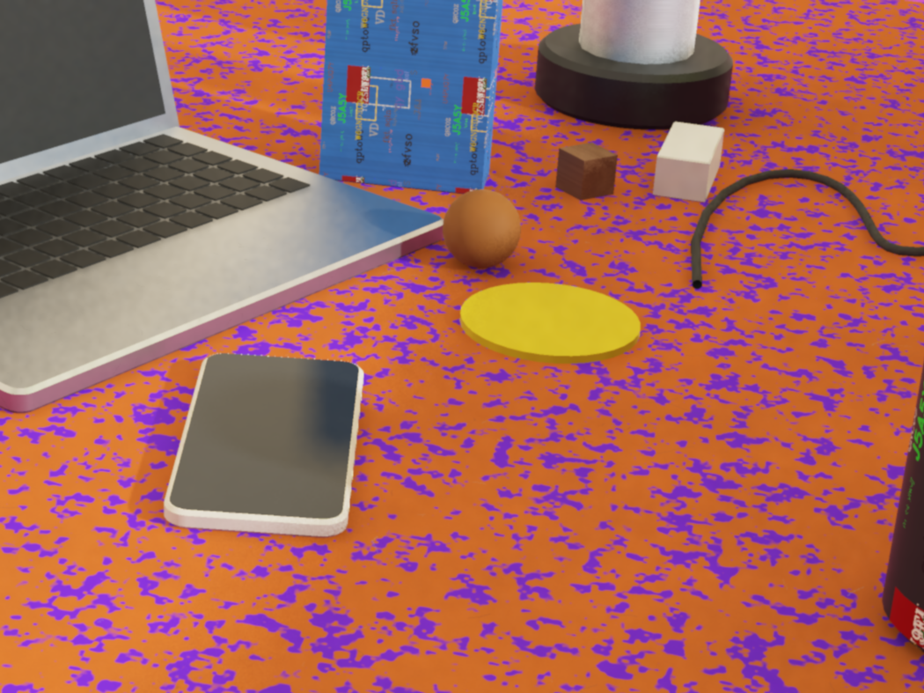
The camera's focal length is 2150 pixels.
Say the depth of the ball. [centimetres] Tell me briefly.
107 centimeters from the camera.
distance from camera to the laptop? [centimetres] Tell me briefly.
112.6 centimeters or so.
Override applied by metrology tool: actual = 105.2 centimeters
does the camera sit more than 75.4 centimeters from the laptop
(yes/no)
yes
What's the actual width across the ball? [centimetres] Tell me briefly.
3.6 centimeters wide.
